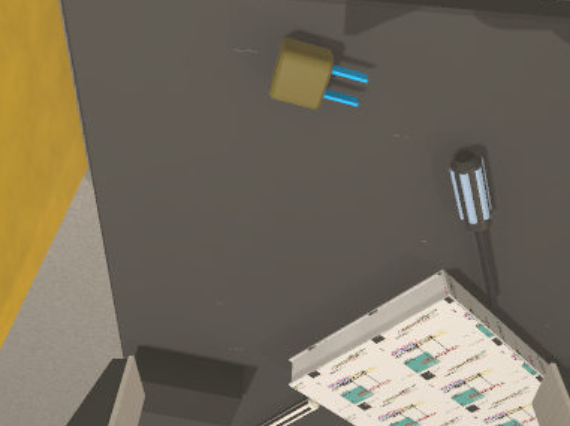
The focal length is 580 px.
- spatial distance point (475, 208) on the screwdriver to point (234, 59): 149 mm
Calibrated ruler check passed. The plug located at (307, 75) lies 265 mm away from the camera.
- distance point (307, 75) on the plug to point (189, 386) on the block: 249 mm
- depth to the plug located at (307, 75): 265 mm
